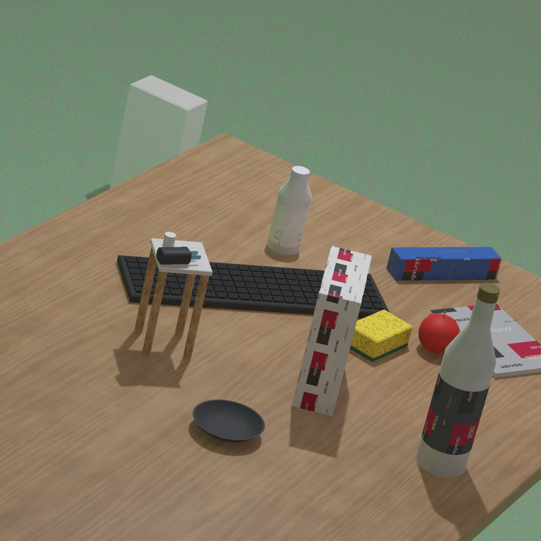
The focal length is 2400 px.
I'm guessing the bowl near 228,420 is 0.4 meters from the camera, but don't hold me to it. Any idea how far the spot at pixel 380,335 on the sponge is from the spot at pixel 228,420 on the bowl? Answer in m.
0.4
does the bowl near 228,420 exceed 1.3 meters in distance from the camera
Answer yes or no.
yes
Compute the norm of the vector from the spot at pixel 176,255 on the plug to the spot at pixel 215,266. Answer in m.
0.3
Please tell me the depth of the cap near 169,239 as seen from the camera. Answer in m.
3.6
